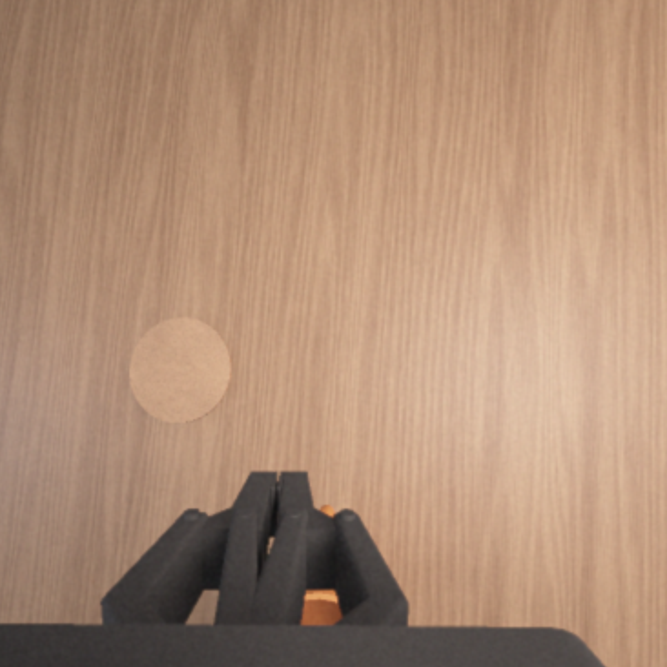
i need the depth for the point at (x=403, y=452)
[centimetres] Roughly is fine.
32 cm.
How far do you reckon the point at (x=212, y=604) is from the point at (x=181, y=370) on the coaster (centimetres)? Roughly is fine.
20 cm.
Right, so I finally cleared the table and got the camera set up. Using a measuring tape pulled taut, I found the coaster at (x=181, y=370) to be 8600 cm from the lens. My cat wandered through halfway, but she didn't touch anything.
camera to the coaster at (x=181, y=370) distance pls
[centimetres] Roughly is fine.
Roughly 34 cm. The 8600 cm figure must have the wrong number or unit.
